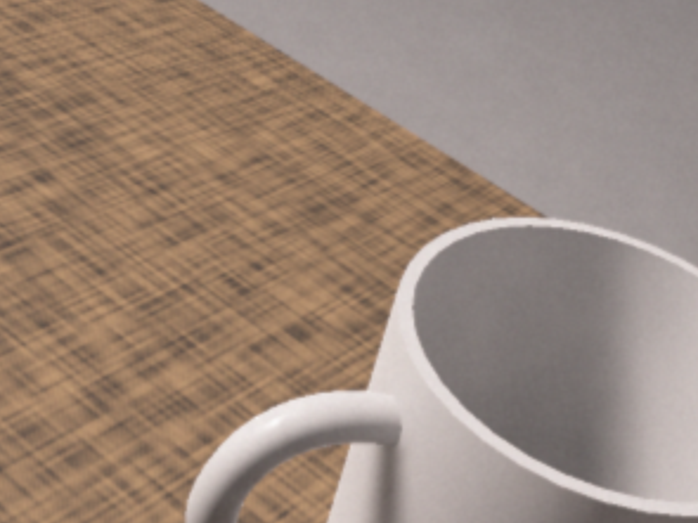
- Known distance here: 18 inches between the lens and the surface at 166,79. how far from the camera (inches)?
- That's 18 inches.
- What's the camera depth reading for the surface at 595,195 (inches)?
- The depth is 69 inches.
